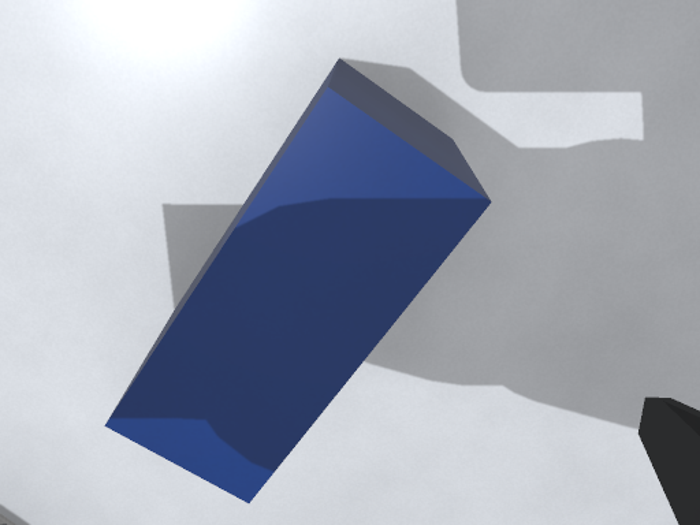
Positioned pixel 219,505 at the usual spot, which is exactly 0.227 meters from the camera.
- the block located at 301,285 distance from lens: 0.131 meters
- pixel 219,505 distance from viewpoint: 0.227 meters
